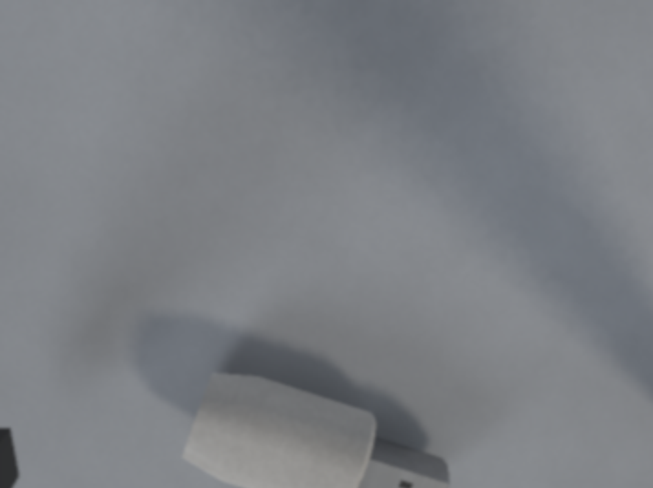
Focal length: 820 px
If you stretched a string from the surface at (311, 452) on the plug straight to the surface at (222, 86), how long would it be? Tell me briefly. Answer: Close to 48 mm.
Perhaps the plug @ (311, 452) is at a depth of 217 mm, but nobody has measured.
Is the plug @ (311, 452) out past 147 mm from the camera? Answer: no
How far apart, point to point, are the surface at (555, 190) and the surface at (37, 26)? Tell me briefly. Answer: Roughly 67 mm.
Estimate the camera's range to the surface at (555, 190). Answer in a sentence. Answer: It's 104 mm away.
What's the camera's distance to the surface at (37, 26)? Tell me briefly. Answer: Somewhere near 101 mm.
